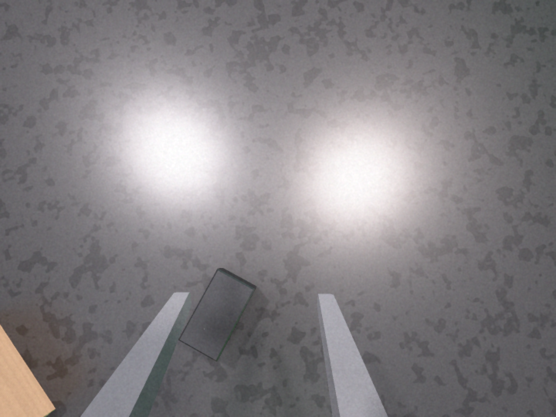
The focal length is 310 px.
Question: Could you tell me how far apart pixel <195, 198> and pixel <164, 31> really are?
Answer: around 12.6 cm

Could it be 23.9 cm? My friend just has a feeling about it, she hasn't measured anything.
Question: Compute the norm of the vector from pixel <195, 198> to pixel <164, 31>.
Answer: around 12.6 cm

